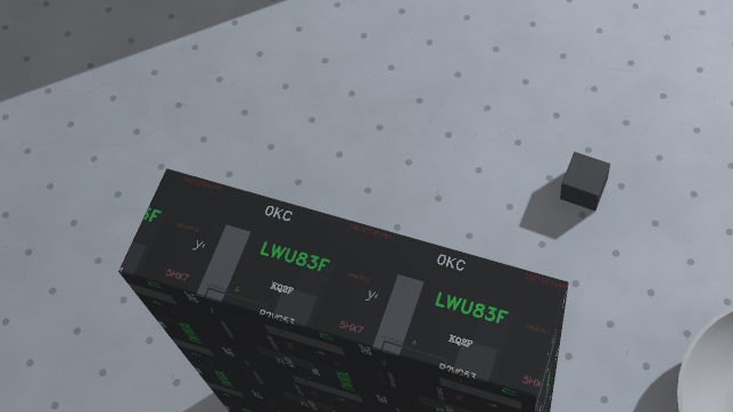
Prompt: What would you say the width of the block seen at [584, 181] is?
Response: The true width of the block seen at [584, 181] is 2.9cm.

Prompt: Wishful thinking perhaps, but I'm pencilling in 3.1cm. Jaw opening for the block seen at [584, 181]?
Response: The span of the block seen at [584, 181] from edge to edge is 2.9cm.

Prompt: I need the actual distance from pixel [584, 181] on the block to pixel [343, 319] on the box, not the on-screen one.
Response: Pixel [584, 181] on the block and pixel [343, 319] on the box are 36.9cm apart.

